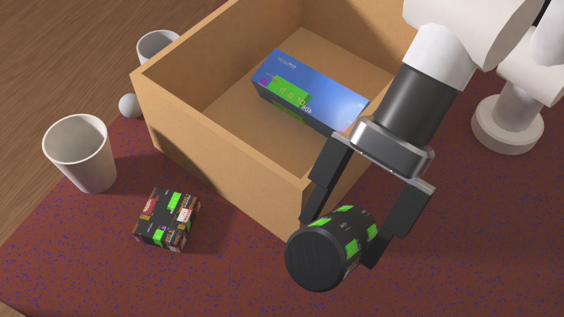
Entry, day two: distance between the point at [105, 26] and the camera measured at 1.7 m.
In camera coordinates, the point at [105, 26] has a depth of 1.7 m.
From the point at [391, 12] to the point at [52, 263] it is 0.487 m.
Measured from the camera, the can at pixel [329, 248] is 0.349 m away.
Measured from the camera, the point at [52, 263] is 0.524 m away.
